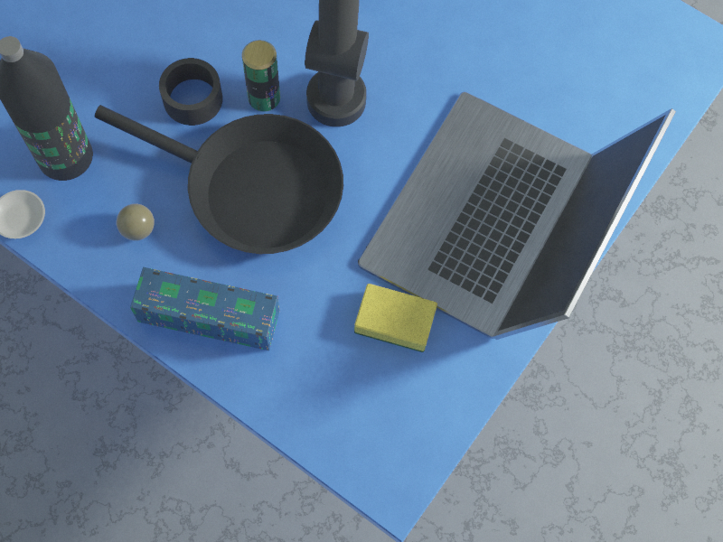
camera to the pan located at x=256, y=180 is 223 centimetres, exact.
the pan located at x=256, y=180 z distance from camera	223 centimetres.
